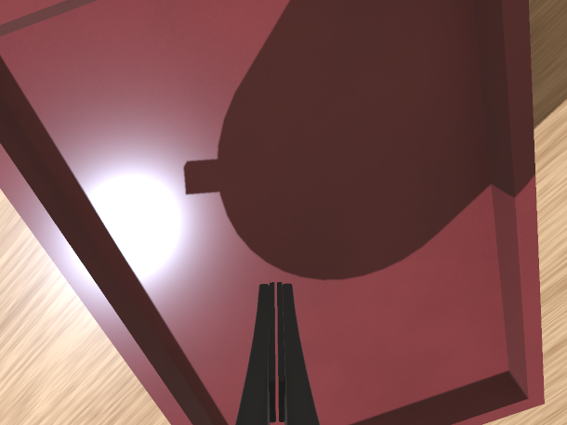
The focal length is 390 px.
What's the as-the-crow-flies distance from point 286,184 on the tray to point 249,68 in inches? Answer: ~1.4 inches.
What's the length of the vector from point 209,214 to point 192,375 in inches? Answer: ~2.8 inches.
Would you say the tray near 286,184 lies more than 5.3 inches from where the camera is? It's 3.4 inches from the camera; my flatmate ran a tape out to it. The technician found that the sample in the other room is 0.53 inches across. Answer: Nope.
